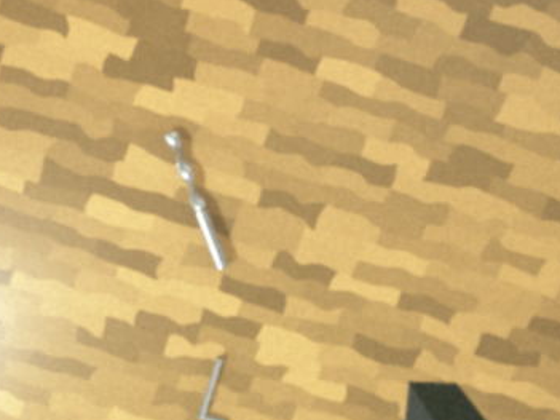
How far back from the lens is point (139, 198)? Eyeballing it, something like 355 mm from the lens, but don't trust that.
approximately 373 mm
